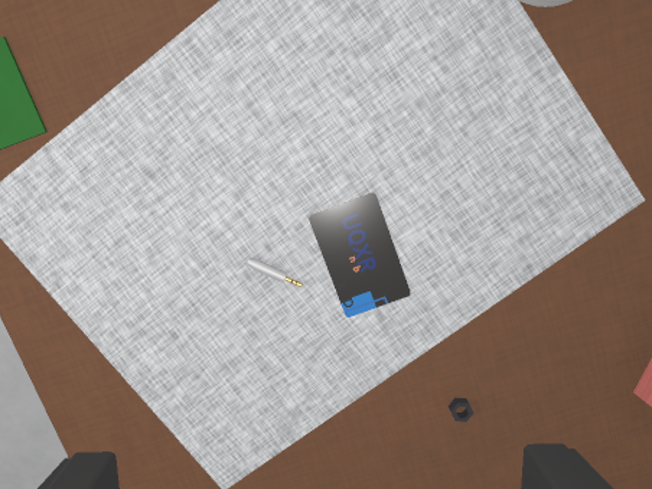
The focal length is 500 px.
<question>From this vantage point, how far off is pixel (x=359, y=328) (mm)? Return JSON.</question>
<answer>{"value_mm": 394}</answer>
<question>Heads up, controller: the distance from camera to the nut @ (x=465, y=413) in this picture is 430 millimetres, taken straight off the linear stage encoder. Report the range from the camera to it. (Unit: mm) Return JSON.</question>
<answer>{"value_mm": 430}</answer>
